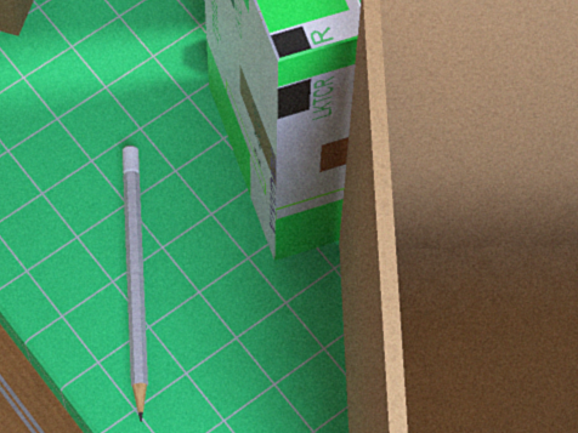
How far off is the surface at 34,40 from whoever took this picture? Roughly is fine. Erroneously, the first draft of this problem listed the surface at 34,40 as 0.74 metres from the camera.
Approximately 0.93 metres.

